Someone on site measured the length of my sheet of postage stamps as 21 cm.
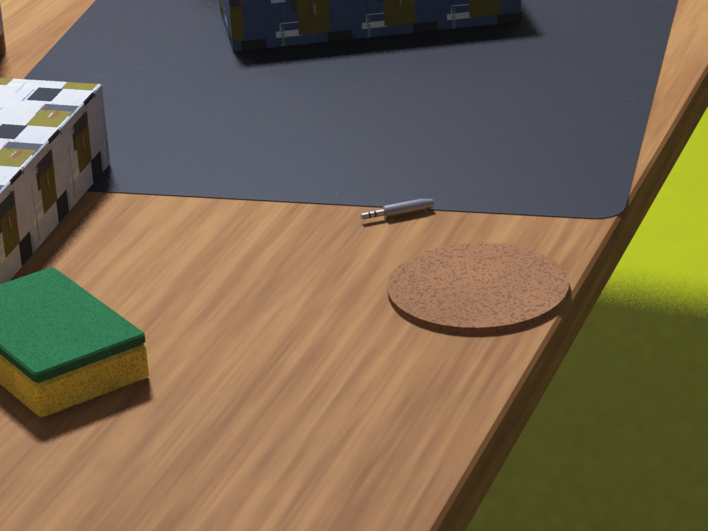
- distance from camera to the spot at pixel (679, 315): 251 cm.
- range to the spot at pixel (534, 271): 115 cm.
